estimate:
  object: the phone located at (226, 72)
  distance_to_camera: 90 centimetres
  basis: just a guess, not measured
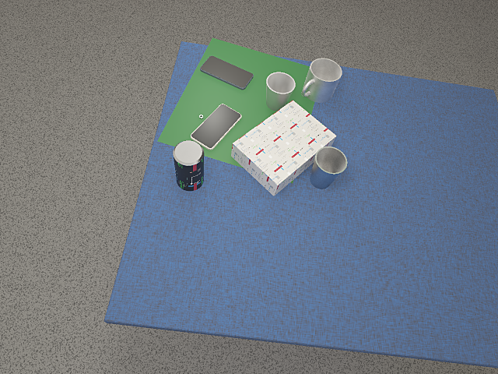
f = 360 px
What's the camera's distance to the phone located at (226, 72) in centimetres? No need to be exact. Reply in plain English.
Looks like 106 centimetres.
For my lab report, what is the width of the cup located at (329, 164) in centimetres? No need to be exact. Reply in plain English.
Approximately 10 centimetres.
